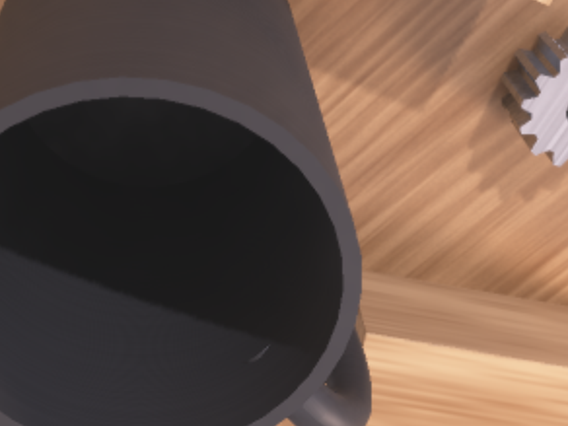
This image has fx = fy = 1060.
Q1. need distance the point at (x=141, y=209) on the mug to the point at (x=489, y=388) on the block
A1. 10.1 cm

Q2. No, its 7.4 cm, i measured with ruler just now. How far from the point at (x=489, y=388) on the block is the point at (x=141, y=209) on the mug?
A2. 7.4 cm

